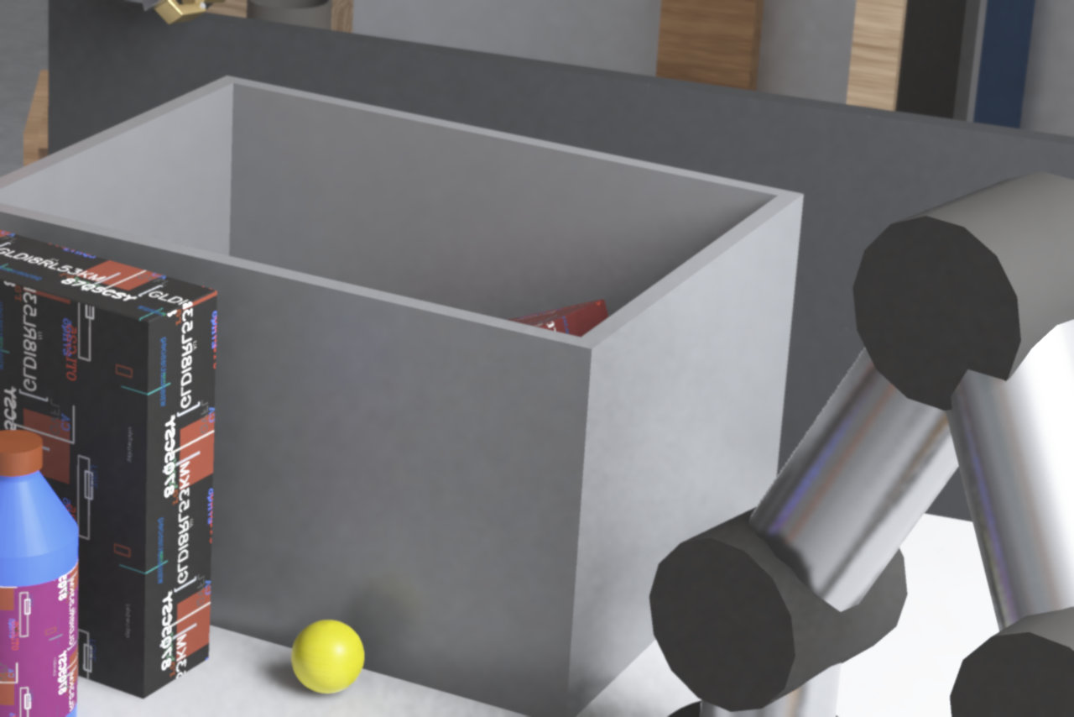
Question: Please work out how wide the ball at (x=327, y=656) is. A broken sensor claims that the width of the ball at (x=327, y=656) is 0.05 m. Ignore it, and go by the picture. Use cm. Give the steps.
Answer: Depth ≈ 168.1 cm
Endpoints: (291, 656), (363, 656)
Apparent span = 363 - 291 = 72 px
Focal length ≈ 3100 px
Physical span = depth × apparent span / focal length = 168.1 × 72 / 3100 = 3.9 cm
